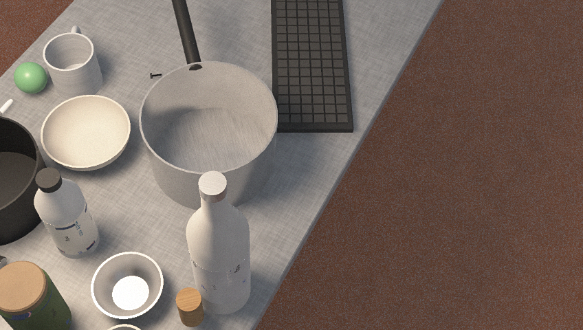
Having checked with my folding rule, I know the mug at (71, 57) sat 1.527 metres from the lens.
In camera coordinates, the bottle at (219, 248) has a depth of 1.061 metres.
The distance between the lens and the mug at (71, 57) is 1.527 metres.
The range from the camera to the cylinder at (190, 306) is 1.196 metres.
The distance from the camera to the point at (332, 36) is 1.596 metres.
